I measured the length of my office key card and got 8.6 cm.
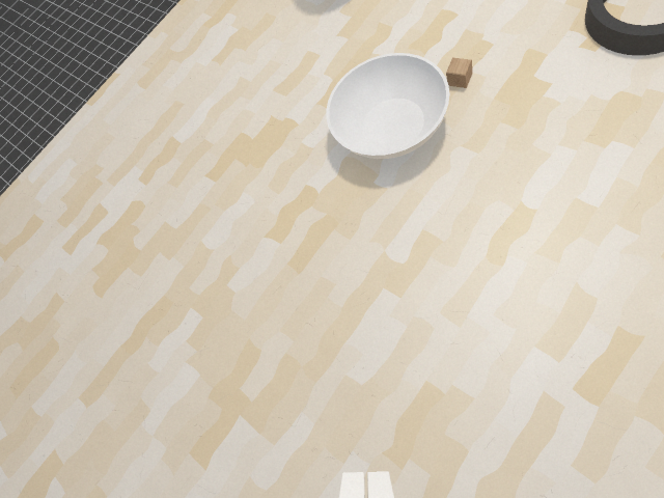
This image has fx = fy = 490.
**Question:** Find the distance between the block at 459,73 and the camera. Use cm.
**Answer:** 47.4 cm

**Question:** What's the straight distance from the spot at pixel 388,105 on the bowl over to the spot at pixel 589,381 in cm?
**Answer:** 31.7 cm

